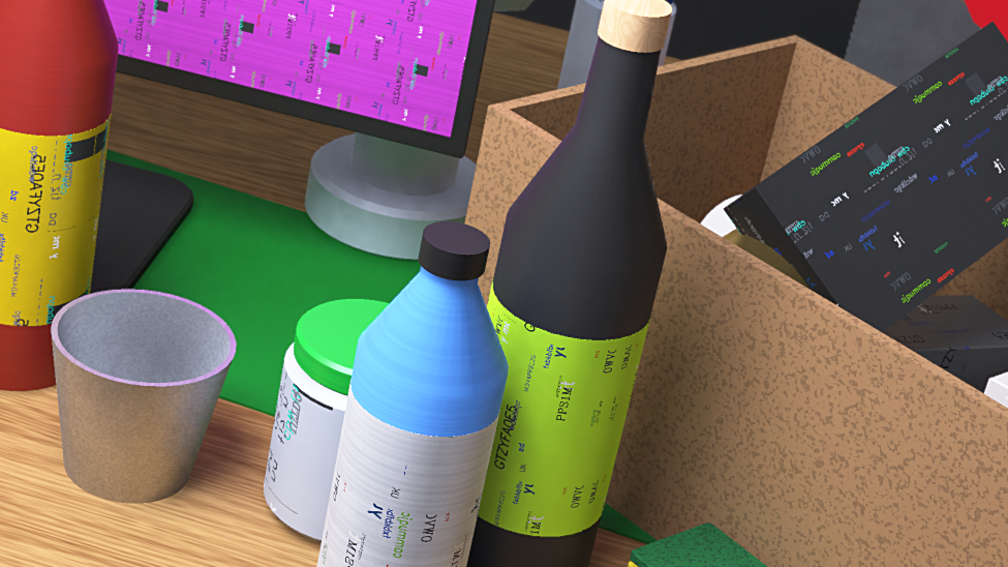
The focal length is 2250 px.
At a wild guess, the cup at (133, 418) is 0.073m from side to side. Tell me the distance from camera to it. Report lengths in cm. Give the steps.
Physical size: about 8.0 cm
Edge pixels: (58, 403), (221, 387)
Size in the image = sqrt((221 - 58)^2 + (403 - 387)^2) = 164 px
Depth = focal length * physical size / size in the image = 2250 * 8.0 / 164 = 109.8 cm
